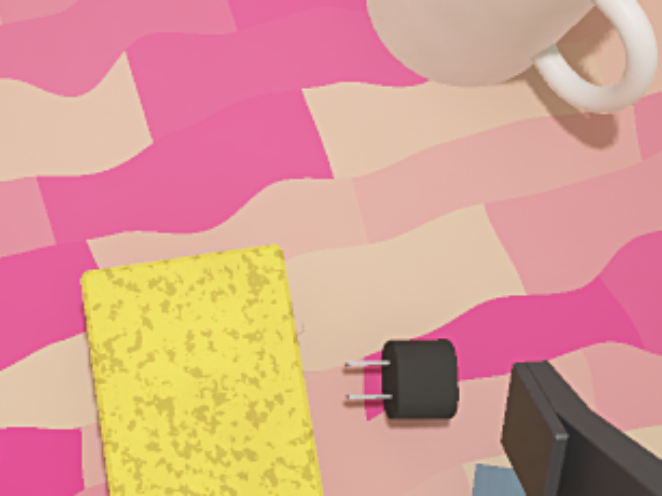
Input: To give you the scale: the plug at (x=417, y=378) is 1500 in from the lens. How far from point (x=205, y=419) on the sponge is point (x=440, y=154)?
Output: Somewhere around 6 in.
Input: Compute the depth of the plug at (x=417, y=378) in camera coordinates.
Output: That 1500 in doesn't fit this picture. I'd estimate 14 in.
